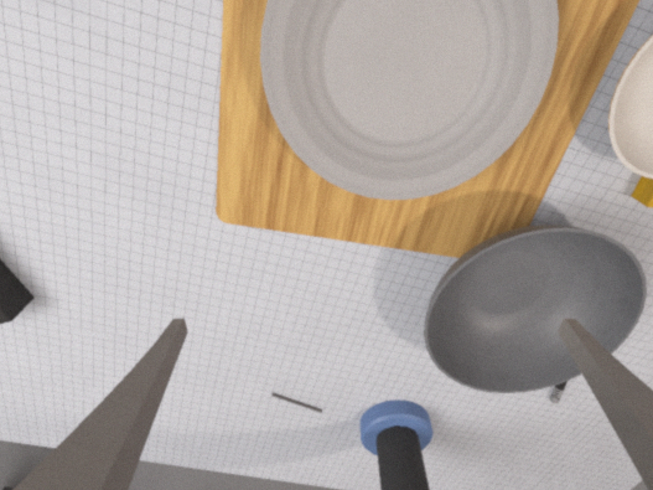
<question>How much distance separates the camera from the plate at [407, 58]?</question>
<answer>Roughly 29.1 cm</answer>
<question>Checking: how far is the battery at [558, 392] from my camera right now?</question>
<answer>Roughly 47.8 cm</answer>
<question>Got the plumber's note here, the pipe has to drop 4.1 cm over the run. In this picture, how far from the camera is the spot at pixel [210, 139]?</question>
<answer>Roughly 33 cm</answer>
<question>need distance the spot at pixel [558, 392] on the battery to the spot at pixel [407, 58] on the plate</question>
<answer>Roughly 42.2 cm</answer>
